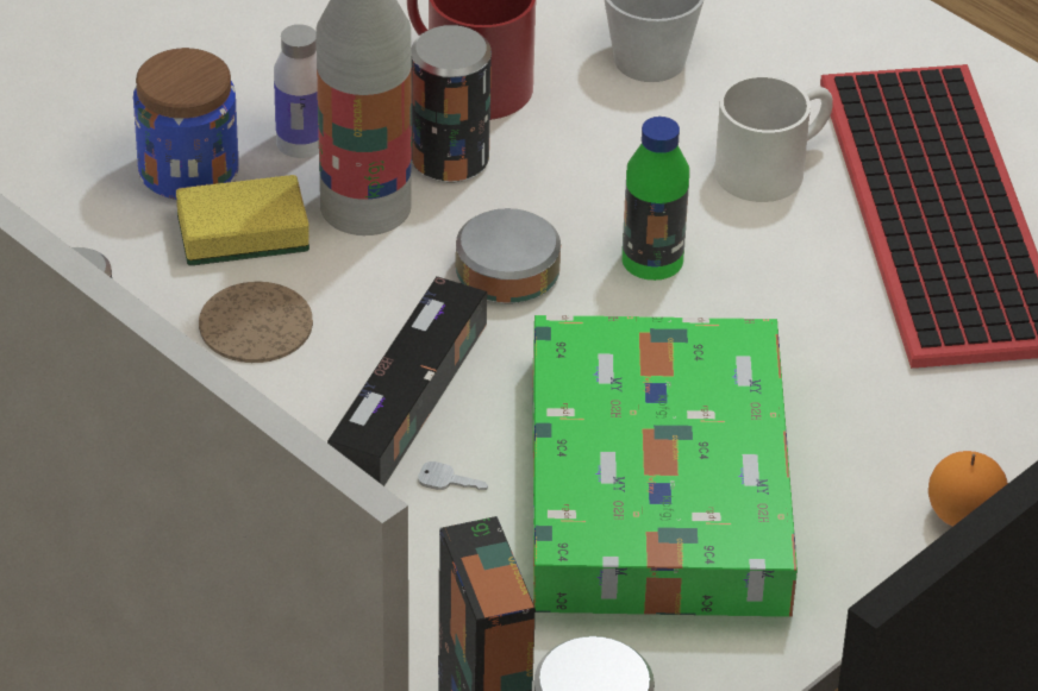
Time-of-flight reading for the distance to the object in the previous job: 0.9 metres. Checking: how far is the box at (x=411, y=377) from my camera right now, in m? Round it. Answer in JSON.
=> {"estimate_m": 2.6}
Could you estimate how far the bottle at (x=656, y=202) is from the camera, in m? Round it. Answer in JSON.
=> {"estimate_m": 2.7}
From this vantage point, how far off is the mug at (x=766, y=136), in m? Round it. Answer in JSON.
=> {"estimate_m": 2.8}
